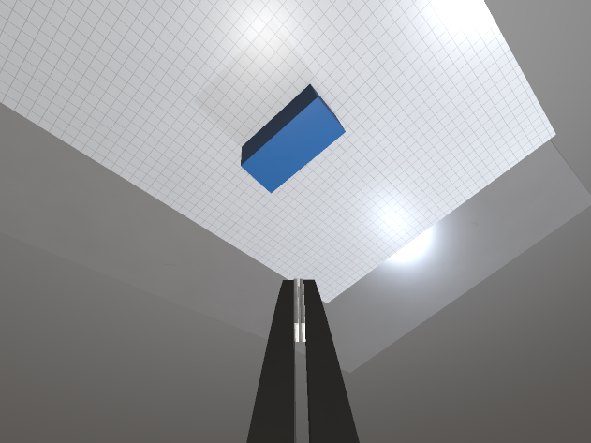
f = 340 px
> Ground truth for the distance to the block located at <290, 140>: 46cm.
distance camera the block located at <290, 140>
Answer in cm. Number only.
46
